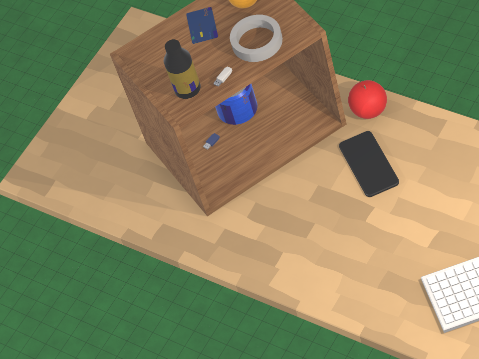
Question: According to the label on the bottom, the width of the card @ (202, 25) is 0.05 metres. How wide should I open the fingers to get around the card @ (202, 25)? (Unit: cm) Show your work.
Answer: Actual span ≈ 5.0 cm (your figure)
No estimate is needed, so the answer is 5.0 cm.
